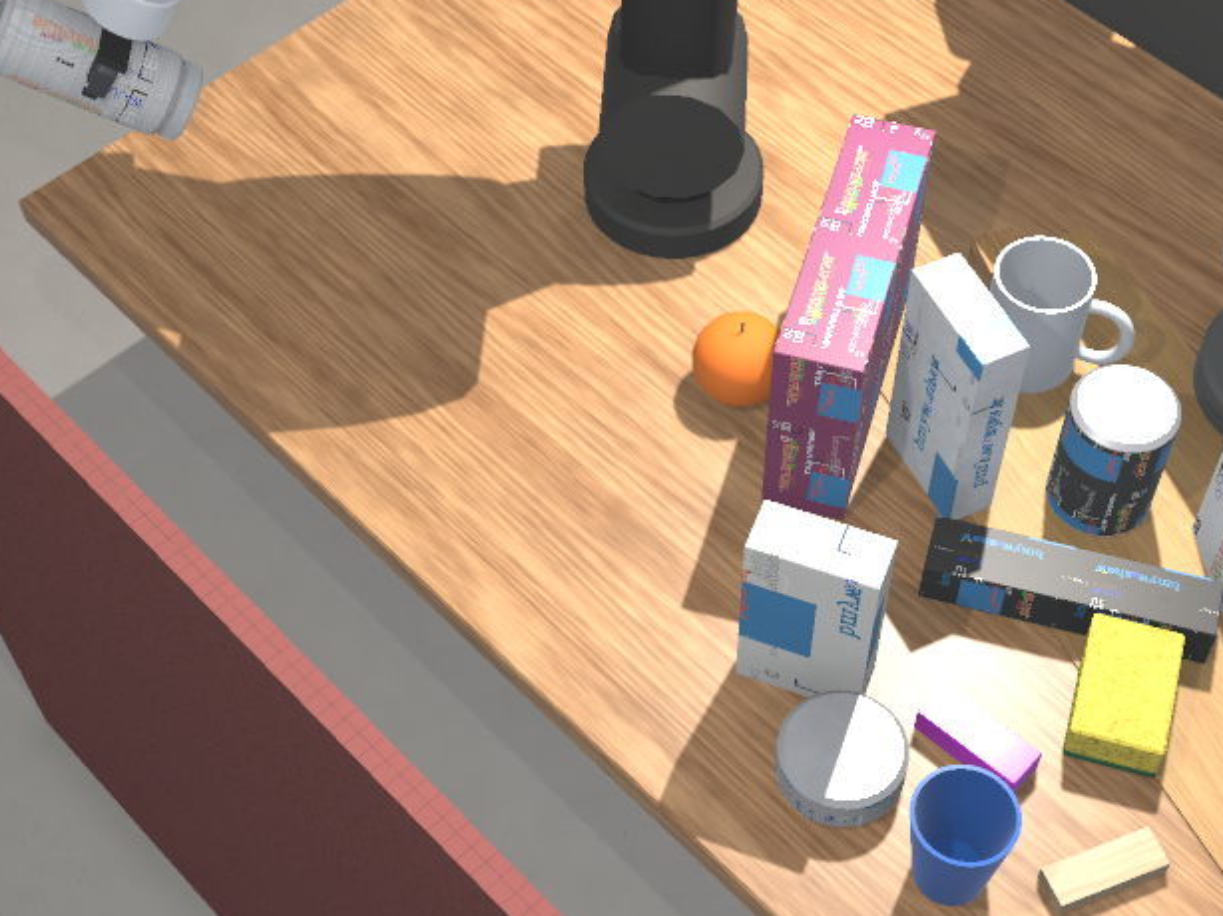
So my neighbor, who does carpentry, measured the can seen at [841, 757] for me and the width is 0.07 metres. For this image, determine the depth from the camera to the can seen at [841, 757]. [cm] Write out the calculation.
Physical size ≈ 7.0 cm (your figure)
Edges: (778, 750), (906, 766)
Size in pixels = √((906 - 778)² + (766 - 750)²) = 129 px
Focal length ≈ 1990 px
Depth = focal length × physical size / size in pixels = 1990 × 7.0 / 129 = 108.0 cm
